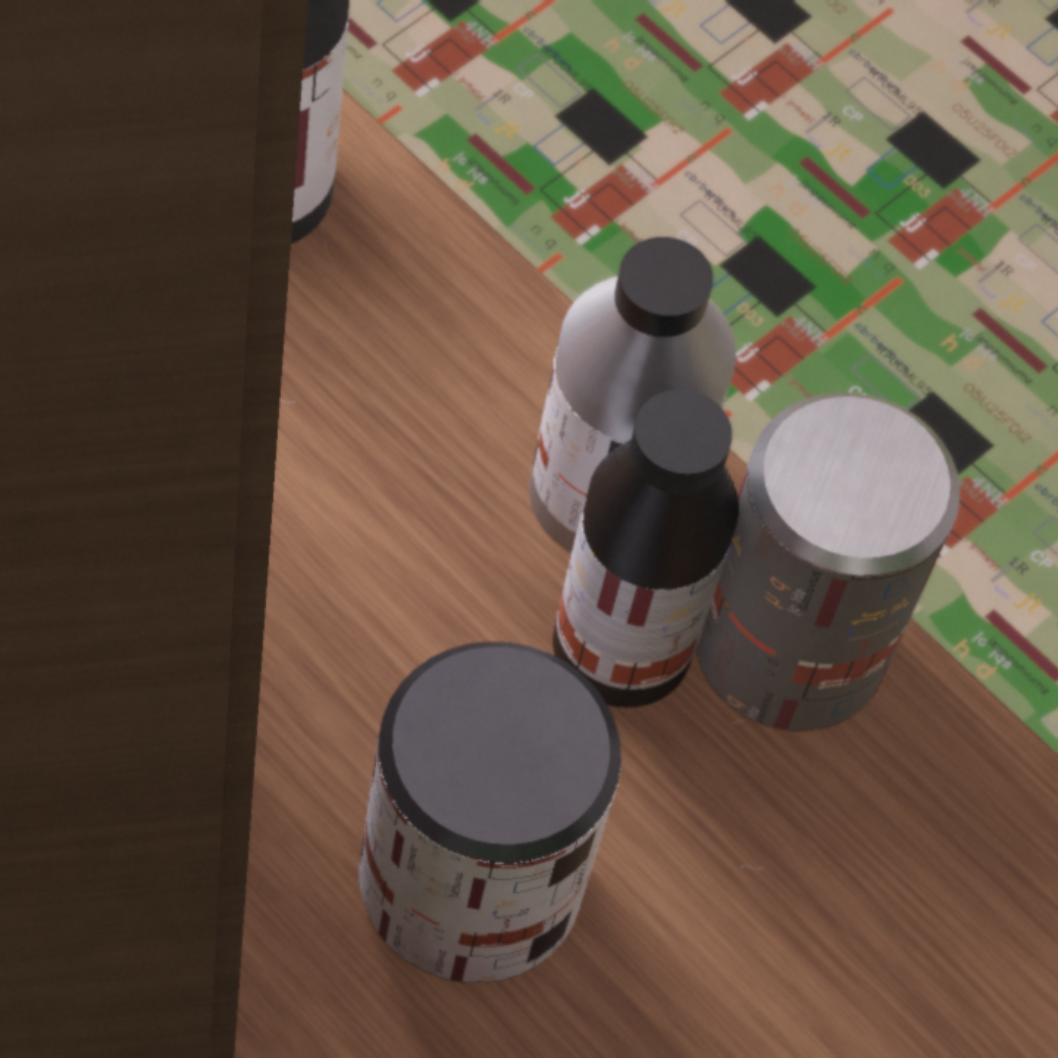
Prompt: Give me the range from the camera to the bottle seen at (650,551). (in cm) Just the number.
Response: 101

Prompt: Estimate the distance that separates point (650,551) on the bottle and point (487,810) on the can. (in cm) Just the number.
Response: 10.6

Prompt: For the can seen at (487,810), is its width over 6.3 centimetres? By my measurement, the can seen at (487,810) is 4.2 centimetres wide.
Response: No.

